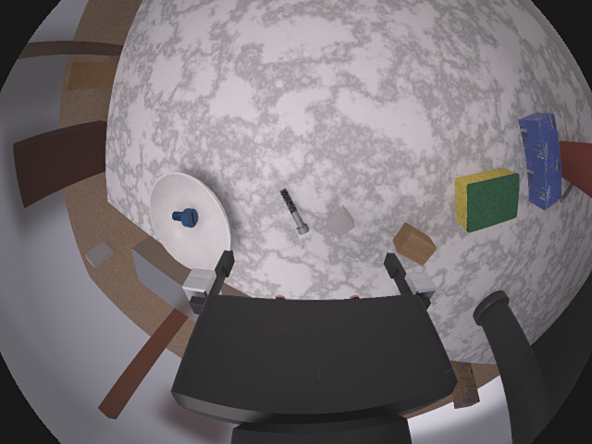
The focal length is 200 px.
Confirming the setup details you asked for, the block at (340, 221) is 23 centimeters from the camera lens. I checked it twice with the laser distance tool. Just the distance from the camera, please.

23 centimeters.

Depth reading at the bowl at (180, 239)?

Approximately 32 centimeters.

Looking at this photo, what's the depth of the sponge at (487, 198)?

Approximately 16 centimeters.

